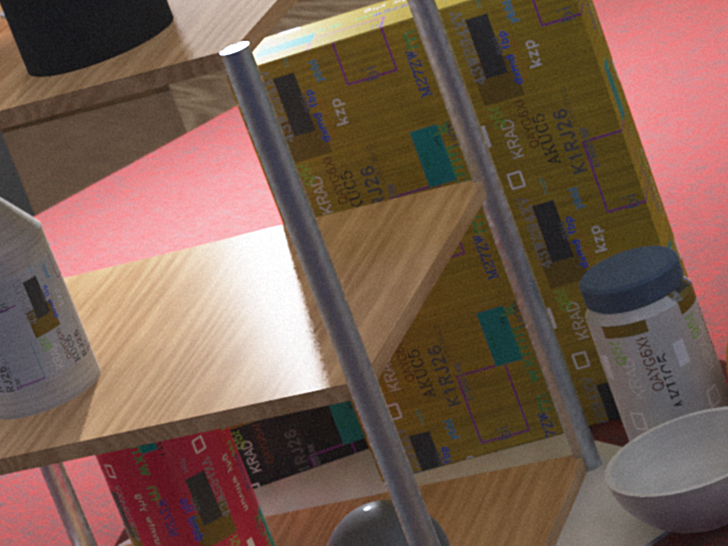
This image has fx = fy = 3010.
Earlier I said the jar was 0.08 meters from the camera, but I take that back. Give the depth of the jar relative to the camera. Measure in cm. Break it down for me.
True size ≈ 9.5 cm
Edge pixels: (622, 252), (679, 417)
Apparent size = √((679 - 622)² + (417 - 252)²) = 175 px
Depth = focal length · true size / apparent size = 3010 · 9.5 / 175 = 163.4 cm
